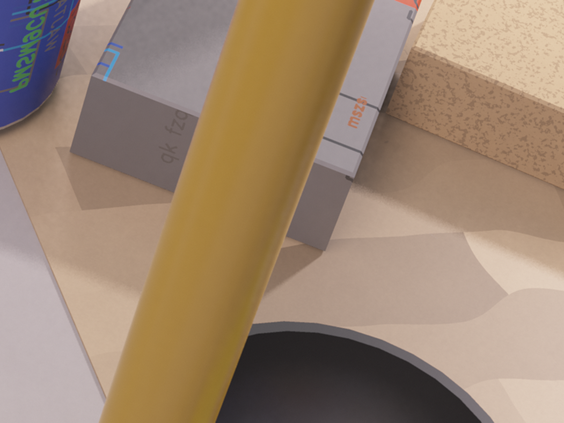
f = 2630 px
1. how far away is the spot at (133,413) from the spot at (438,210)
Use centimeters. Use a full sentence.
The direct distance between the spot at (438,210) and the spot at (133,413) works out to 27.6 cm.
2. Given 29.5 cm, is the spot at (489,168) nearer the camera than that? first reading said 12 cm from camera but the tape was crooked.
no
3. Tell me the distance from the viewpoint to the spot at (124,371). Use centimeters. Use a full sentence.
In camera coordinates, the spot at (124,371) has a depth of 42.8 cm.
